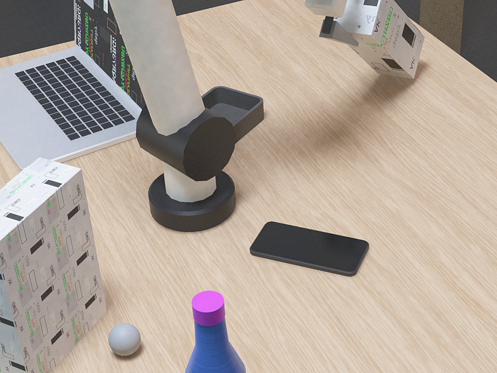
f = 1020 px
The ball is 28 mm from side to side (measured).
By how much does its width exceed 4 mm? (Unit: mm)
24
